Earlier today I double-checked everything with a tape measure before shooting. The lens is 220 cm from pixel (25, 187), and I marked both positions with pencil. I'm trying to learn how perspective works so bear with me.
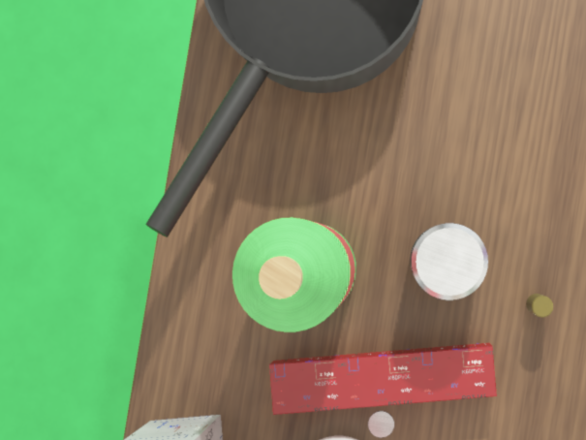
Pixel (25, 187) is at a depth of 220 cm.
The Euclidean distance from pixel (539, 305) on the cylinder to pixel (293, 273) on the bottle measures 35.5 cm.
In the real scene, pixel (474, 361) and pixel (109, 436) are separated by 109 cm, point to point.
